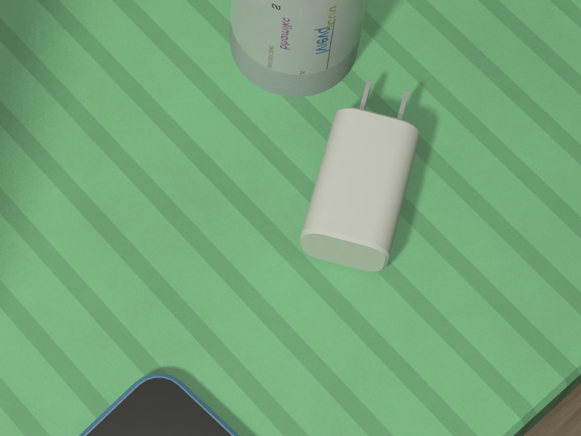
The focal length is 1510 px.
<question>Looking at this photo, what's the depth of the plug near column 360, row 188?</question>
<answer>about 18.5 inches</answer>
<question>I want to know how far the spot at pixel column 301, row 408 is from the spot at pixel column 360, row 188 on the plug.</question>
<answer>about 2.8 inches</answer>
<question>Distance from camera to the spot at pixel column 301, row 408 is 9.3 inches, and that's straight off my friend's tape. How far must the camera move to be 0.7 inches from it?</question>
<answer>8.6 inches</answer>
